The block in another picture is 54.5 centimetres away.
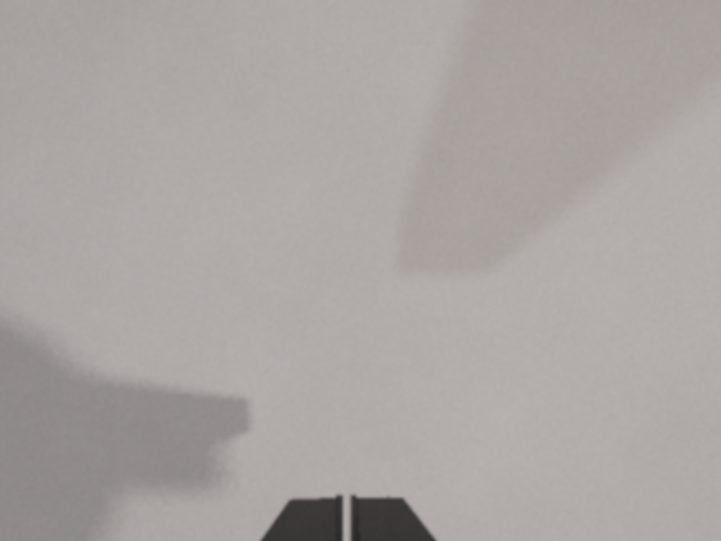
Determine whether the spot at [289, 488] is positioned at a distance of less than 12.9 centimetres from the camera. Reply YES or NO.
NO.
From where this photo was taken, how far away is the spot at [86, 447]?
15.8 centimetres.
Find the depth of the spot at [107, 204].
14.6 centimetres.
